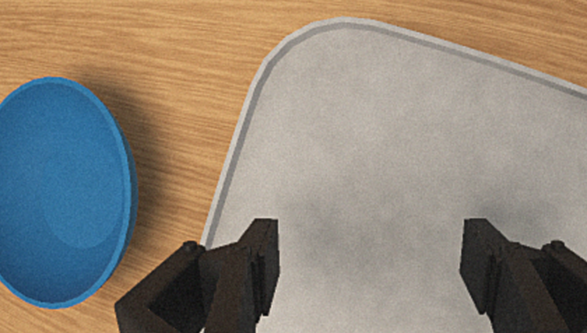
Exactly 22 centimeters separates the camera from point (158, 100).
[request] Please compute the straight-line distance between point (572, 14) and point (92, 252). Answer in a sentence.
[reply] The segment joining point (572, 14) and point (92, 252) has a length of 24.4 centimeters.
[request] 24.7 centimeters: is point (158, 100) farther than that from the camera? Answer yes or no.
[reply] no
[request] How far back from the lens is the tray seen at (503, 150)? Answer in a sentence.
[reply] Relative to the camera, the tray seen at (503, 150) sits at a depth of 17.9 centimeters.
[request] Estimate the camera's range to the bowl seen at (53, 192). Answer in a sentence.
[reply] The distance between the lens and the bowl seen at (53, 192) is 22.9 centimeters.
